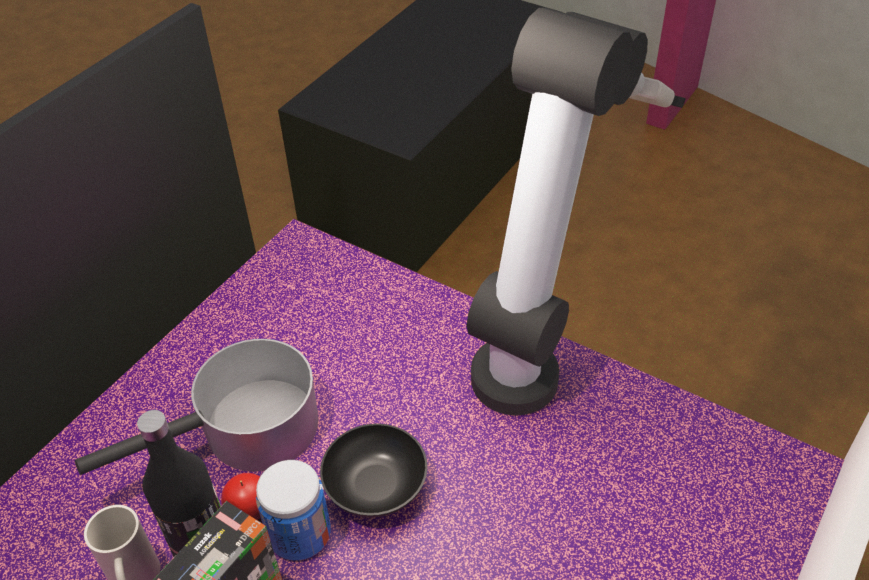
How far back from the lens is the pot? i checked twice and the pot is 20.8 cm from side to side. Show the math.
Physical span = 20.8 cm (as stated)
Edges: (196, 373), (315, 434)
Apparent span = √((315 − 196)² + (434 − 373)²) = 134 px
Focal length ≈ 930 px
Distance from the camera = focal length × physical span / apparent span = 930 × 20.8 / 134 = 144.4 cm
